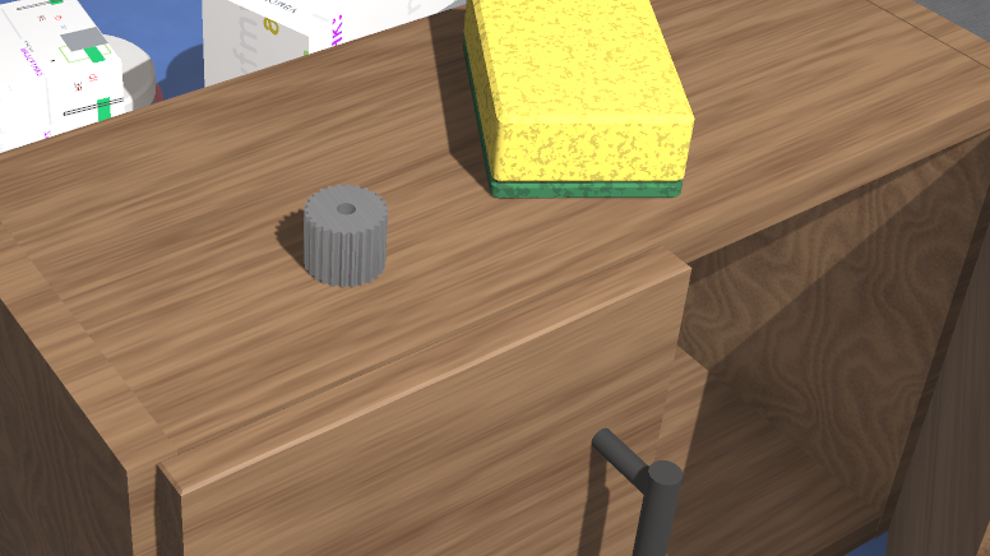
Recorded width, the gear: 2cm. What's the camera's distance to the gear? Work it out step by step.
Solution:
True size ≈ 2.0 cm (your figure)
Edges: (304, 235), (385, 235)
Size in pixels = 385 − 304 = 81 px
Focal length ≈ 1610 px
Distance = focal length × true size ÷ size in pixels = 1610 × 2.0 ÷ 81 = 39.8 cm
